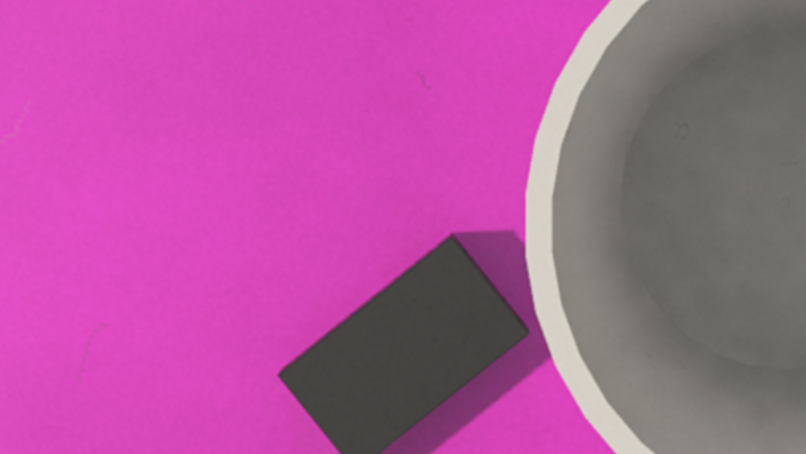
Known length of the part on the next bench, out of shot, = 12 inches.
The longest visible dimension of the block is 1.2 inches.
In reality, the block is 0.7 inches wide.
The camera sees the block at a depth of 17.9 inches.
